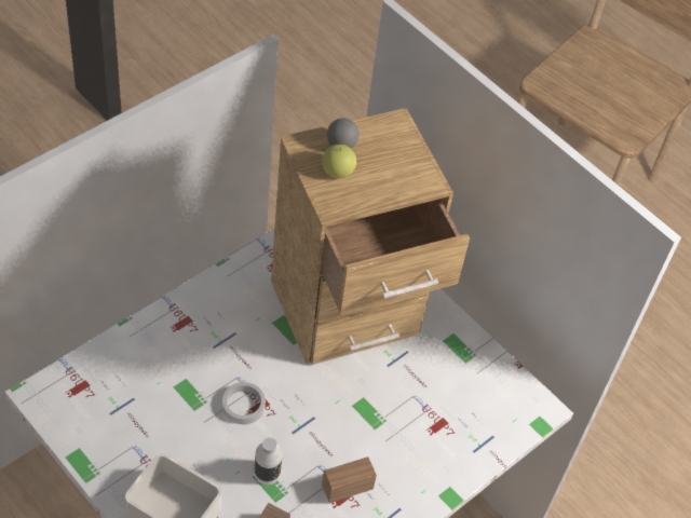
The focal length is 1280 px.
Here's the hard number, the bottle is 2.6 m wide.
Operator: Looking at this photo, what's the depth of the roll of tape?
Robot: 2.82 m
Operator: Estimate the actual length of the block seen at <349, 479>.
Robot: 0.12 m
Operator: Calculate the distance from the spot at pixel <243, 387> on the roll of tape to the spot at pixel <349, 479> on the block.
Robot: 0.34 m
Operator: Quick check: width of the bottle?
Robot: I think there's been a mix-up: it looks like 0.06 m, not 2.6 m.
